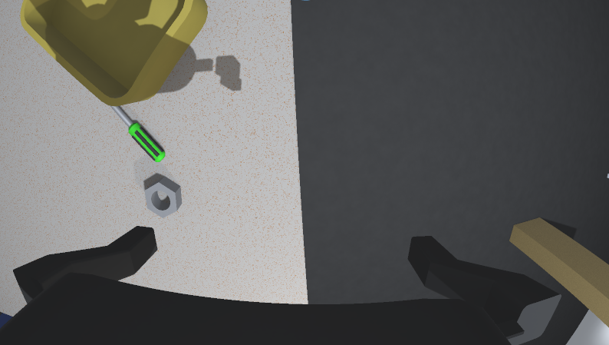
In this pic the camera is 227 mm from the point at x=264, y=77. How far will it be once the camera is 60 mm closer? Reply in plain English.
It works out to 167 mm.
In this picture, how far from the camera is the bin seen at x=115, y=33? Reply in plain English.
Depth: 195 mm.
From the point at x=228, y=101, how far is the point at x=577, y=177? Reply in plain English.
I get 1949 mm.
